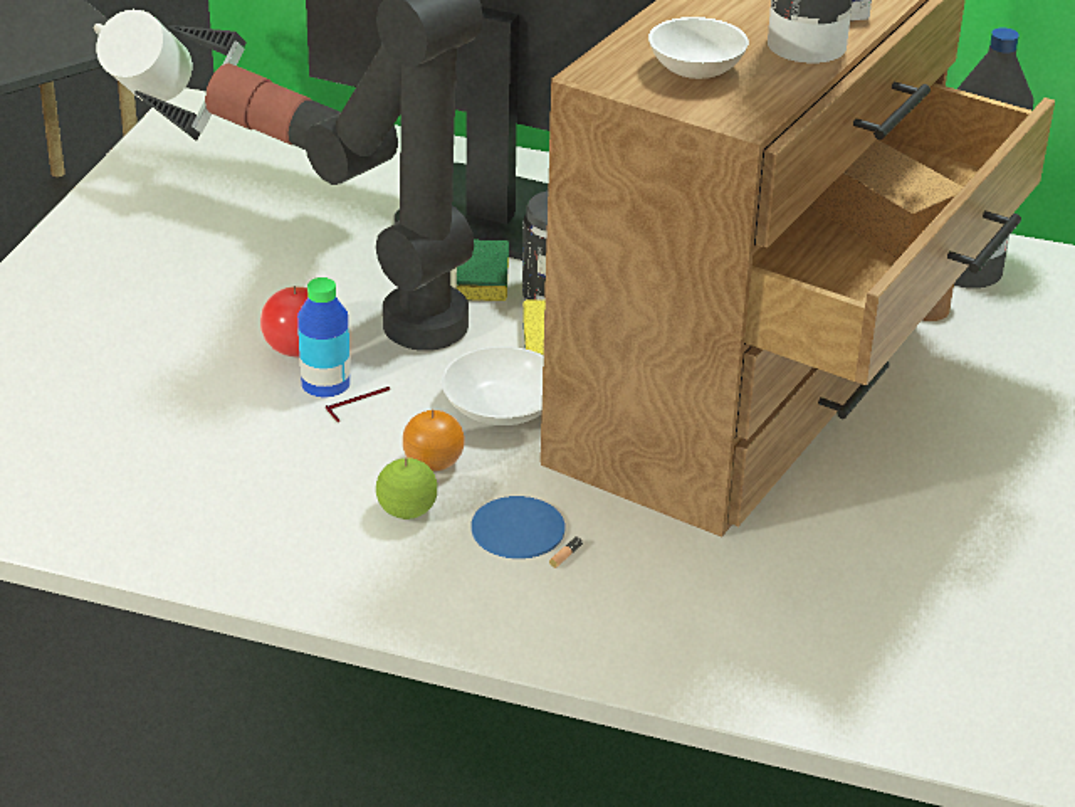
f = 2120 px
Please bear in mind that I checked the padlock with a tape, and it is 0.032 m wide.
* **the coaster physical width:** 0.09 m
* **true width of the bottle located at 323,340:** 0.05 m
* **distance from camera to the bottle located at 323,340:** 2.28 m
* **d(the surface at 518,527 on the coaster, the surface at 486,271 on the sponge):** 0.44 m
